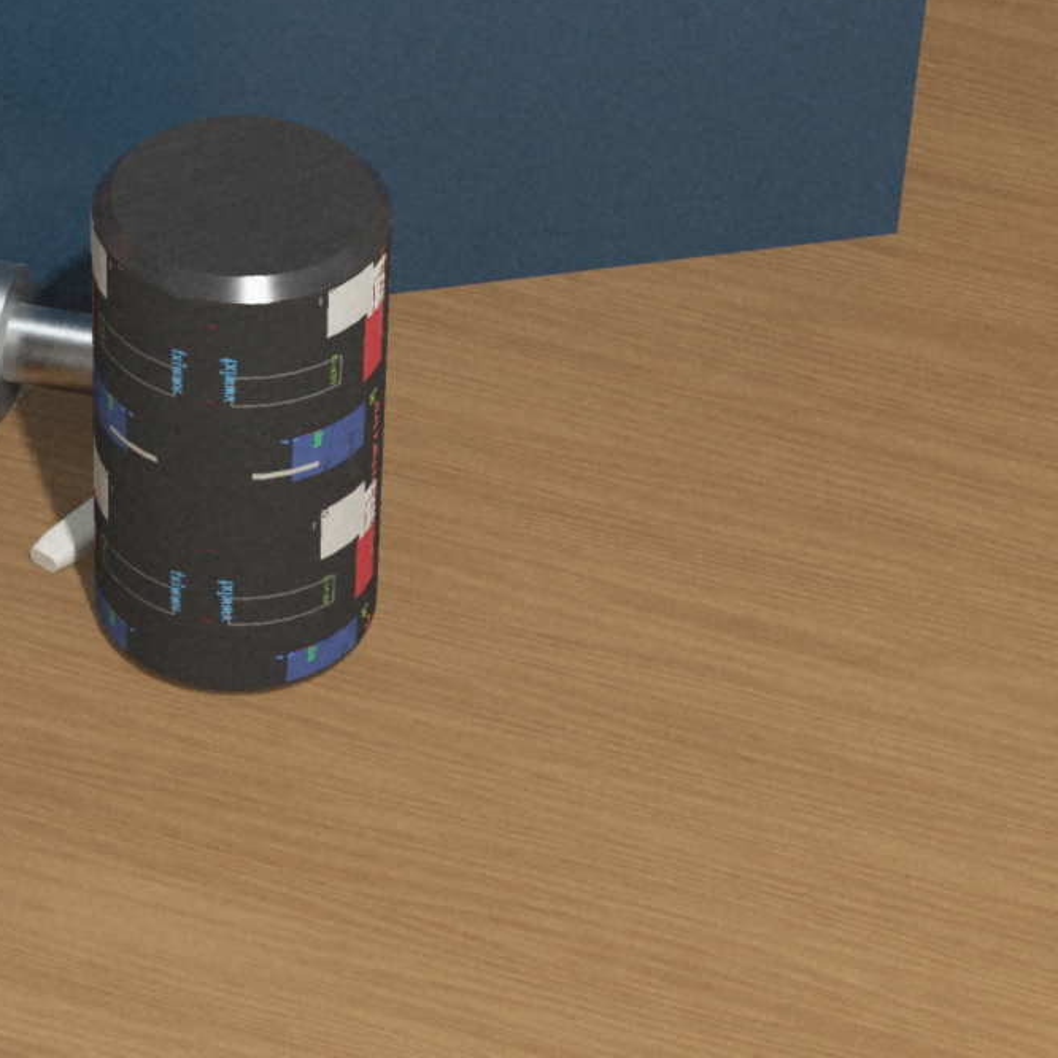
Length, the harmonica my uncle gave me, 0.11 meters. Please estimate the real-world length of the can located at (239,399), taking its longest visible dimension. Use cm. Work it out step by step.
Distance from the camera: about 112.4 cm
Opposite edges: (242, 115), (242, 690)
Apparent size = 690 - 115 = 575 px
Focal length: about 4970 px
Actual size = distance from the camera * apparent size / focal length = 112.4 * 575 / 4970 = 13.0 cm
